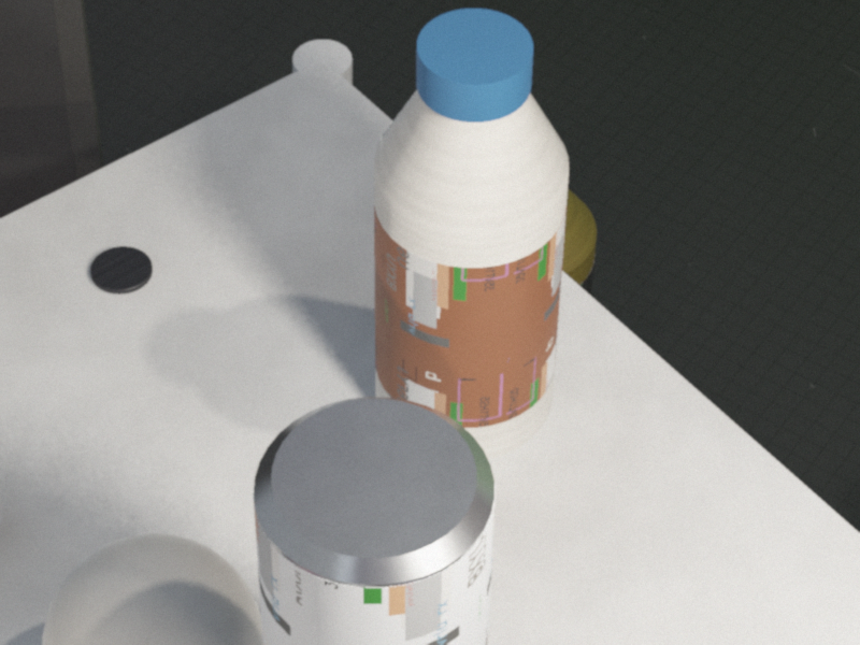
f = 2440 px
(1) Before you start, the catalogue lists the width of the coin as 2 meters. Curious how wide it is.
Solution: 2 meters can't be right. It looks like about 0.019 meters.
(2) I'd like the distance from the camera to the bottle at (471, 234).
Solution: It's 0.642 meters away.
